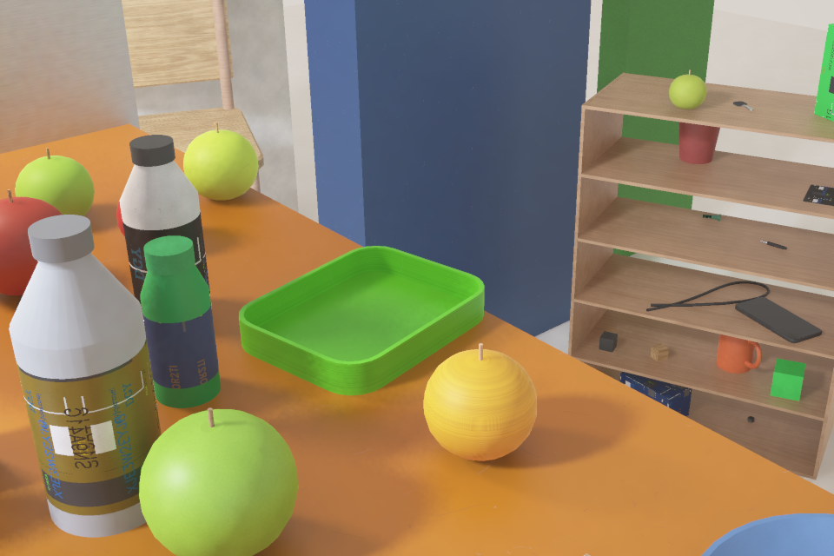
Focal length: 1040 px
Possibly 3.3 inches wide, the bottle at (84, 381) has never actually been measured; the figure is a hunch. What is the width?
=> ~2.6 inches
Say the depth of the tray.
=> ~30.3 inches
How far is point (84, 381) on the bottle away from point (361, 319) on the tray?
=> ~11 inches
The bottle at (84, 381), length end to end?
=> ~6.9 inches
